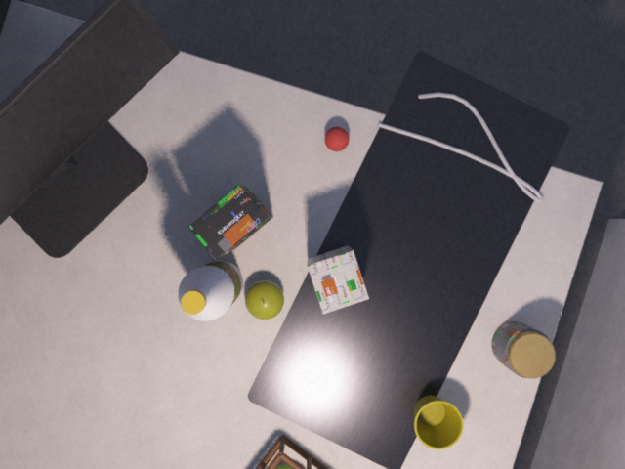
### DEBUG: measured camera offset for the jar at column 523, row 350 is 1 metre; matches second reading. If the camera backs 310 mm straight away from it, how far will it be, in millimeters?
That would be 1310 mm.

